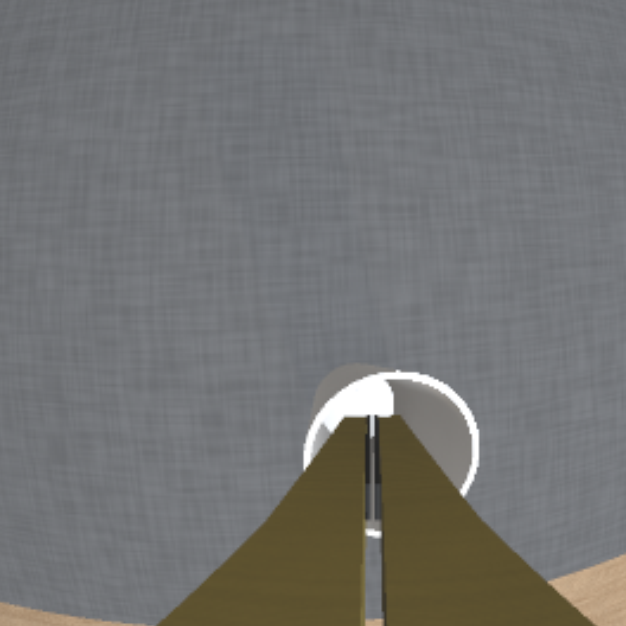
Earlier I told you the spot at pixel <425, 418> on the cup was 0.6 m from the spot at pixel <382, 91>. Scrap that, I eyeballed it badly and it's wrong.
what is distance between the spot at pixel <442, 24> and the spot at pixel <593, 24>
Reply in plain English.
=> roughly 0.144 m
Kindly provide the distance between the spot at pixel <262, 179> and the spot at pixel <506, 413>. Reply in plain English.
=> That's roughly 0.227 m.
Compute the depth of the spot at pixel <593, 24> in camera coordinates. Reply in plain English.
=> Somewhere near 0.319 m.
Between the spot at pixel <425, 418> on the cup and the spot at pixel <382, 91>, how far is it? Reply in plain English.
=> Estimated: 0.213 m.
